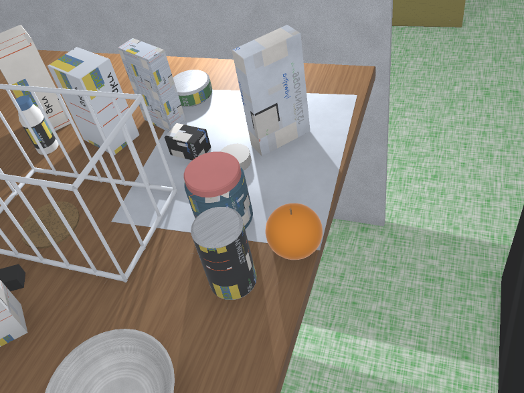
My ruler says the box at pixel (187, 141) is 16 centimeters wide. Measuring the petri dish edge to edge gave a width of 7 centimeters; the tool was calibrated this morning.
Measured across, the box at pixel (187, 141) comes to 16 centimeters.
